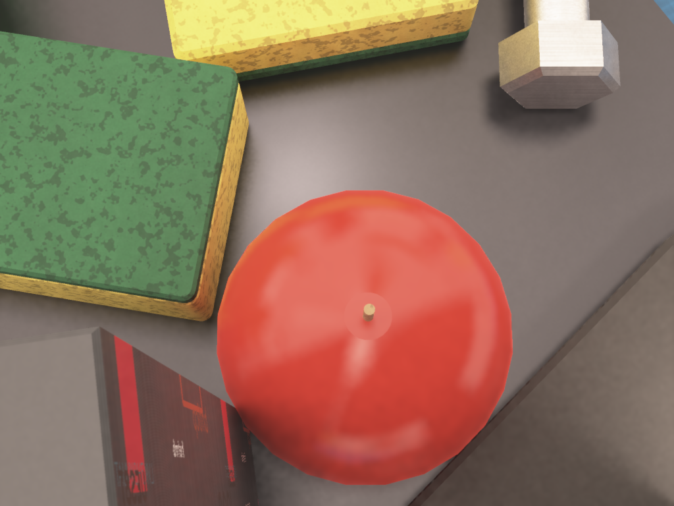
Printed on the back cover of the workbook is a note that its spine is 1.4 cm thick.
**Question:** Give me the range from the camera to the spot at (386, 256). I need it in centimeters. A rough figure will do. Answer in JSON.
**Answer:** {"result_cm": 24}

